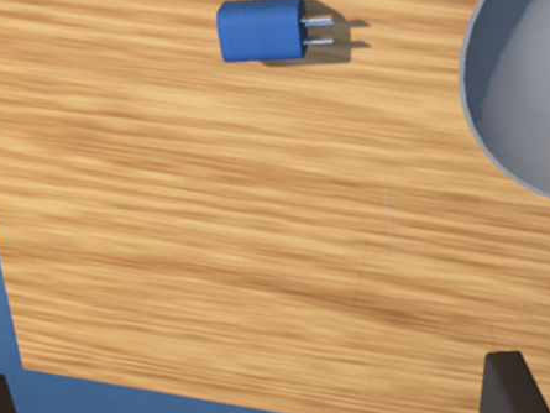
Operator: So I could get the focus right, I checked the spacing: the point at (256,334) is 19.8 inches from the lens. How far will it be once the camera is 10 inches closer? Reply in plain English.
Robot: It works out to 9.8 inches.
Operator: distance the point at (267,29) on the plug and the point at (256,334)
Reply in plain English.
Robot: Measured point to point, the point at (267,29) on the plug and the point at (256,334) are 9.8 inches apart.
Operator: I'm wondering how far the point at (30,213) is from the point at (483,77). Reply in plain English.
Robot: Measured in 3D, the distance from the point at (483,77) to the point at (30,213) is 12.4 inches.
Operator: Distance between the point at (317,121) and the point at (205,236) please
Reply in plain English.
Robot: The direct distance between the point at (317,121) and the point at (205,236) works out to 4.7 inches.
